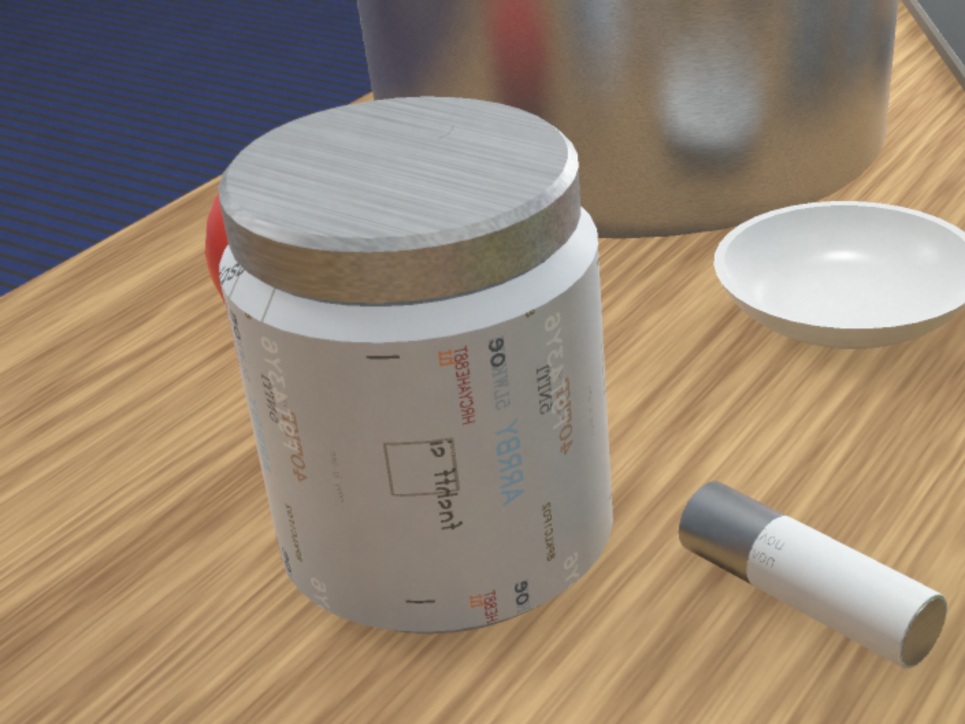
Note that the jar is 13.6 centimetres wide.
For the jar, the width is 13.6 centimetres.
